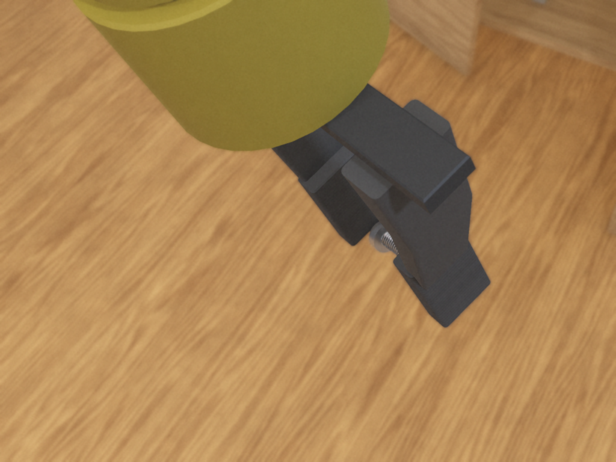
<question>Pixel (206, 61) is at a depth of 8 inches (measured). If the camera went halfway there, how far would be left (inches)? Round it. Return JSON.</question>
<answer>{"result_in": 4}</answer>
